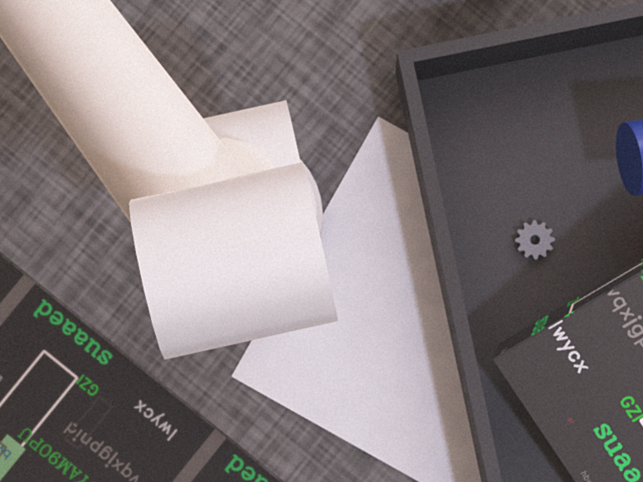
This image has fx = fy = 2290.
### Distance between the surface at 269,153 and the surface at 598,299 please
Roughly 25.1 centimetres.

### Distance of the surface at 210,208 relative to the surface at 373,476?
Roughly 45.2 centimetres.

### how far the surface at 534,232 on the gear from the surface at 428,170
Roughly 10.4 centimetres.

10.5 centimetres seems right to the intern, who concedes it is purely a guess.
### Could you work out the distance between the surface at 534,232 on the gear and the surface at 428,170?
Roughly 10.4 centimetres.

